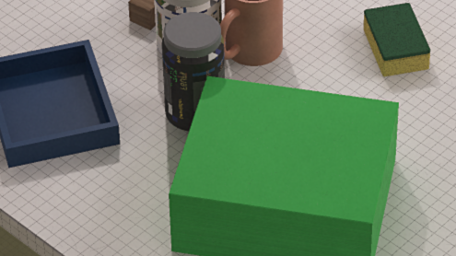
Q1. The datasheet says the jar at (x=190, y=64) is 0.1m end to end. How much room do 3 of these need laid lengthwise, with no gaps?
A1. 0.3m.

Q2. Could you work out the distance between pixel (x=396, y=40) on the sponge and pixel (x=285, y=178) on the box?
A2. 0.26m.

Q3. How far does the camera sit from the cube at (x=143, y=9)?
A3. 1.92m.

